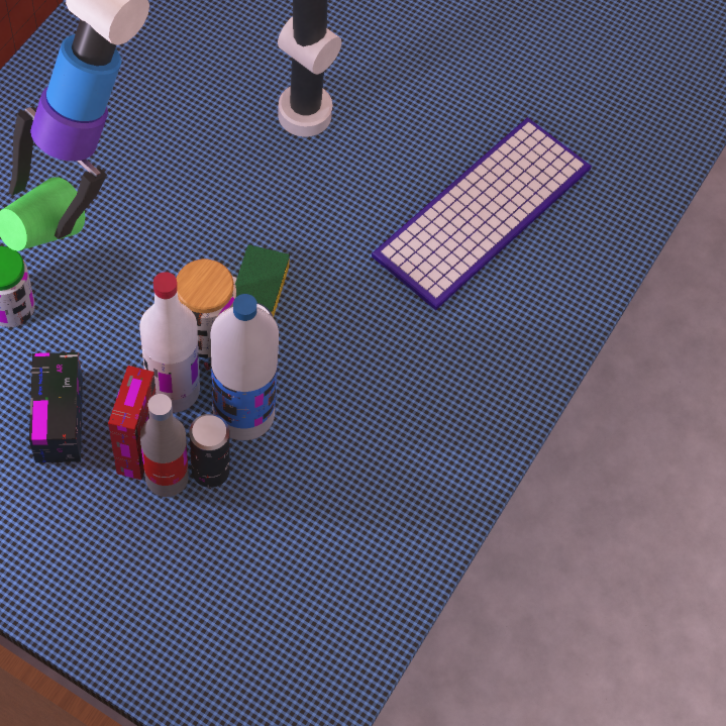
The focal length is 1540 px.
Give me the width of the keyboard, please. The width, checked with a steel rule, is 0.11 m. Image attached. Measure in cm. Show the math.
Real size ≈ 11.0 cm, as given
So the width is 11.0 cm.
